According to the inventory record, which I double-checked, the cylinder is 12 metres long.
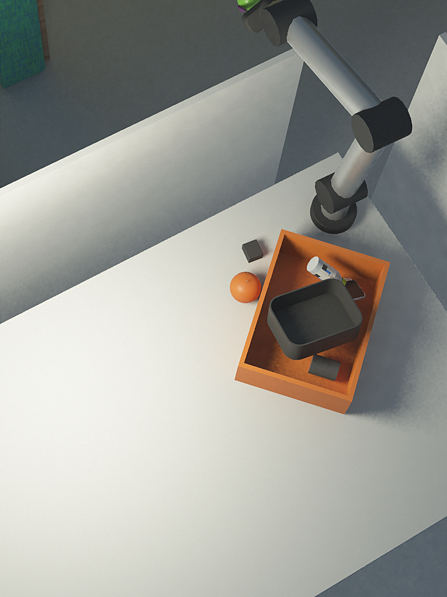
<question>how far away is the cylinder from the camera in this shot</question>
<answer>The cylinder sits about 3.13 metres away.</answer>
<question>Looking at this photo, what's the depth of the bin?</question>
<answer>That's 3.13 metres.</answer>
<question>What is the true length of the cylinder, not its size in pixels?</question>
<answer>I think there's been a mix-up: it looks like 0.07 metres, not 12 metres.</answer>
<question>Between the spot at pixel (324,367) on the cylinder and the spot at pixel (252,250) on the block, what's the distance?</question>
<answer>About 0.38 metres apart.</answer>
